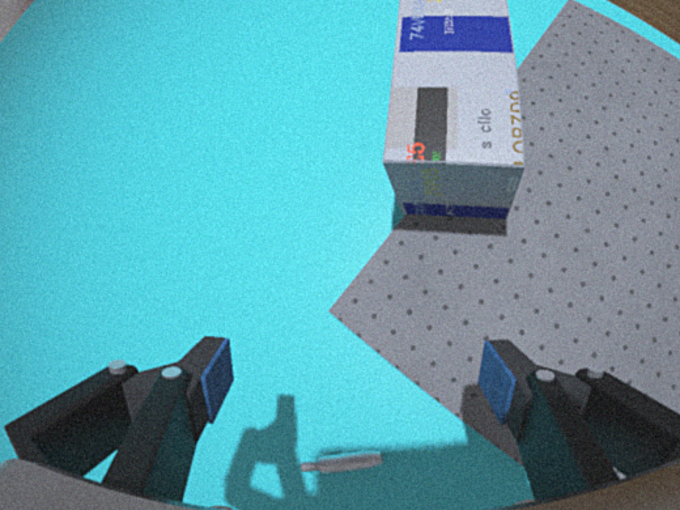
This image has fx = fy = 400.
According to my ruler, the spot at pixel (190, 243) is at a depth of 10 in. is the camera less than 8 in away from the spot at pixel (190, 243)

No

